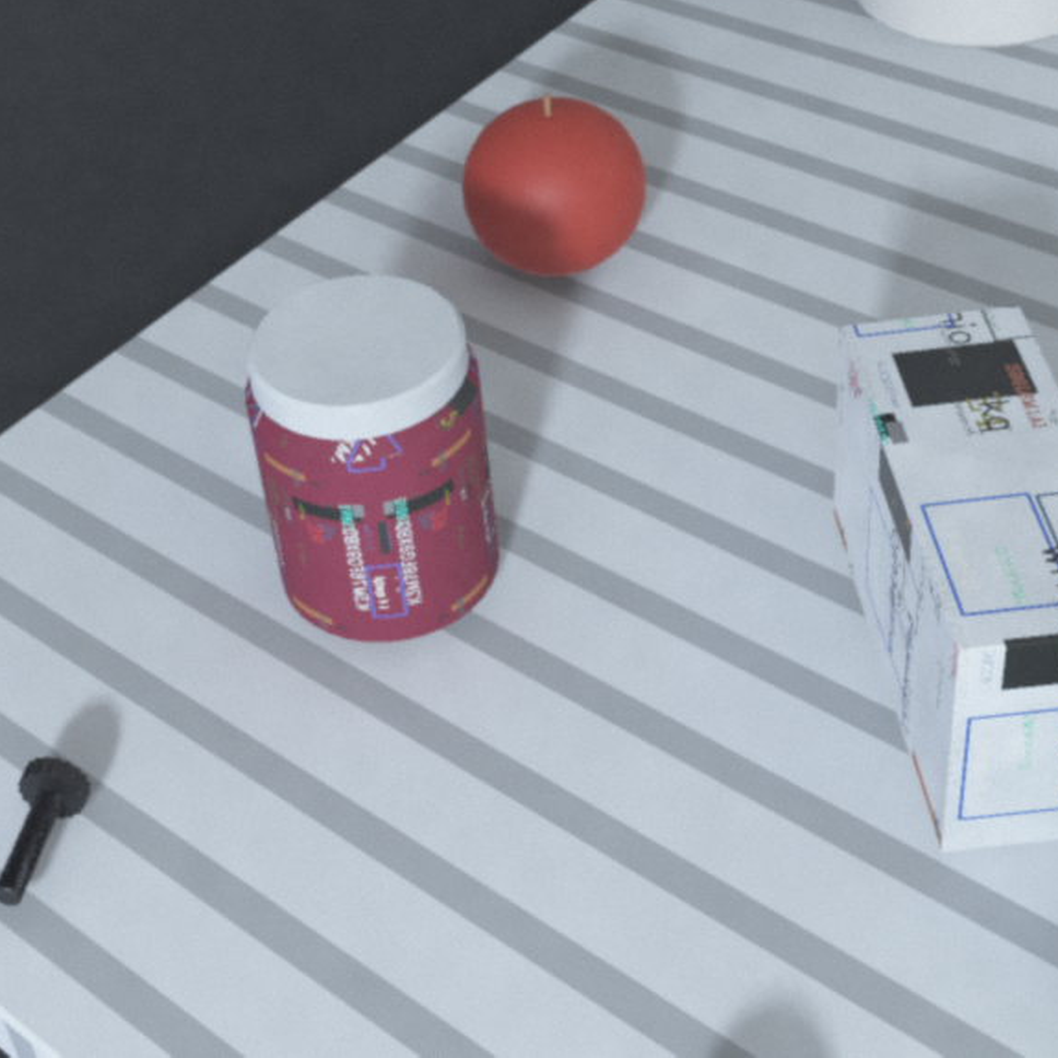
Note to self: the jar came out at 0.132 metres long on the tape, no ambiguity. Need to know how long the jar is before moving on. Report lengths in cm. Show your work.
True span ≈ 13.2 cm (as stated)
So the length is 13.2 cm.
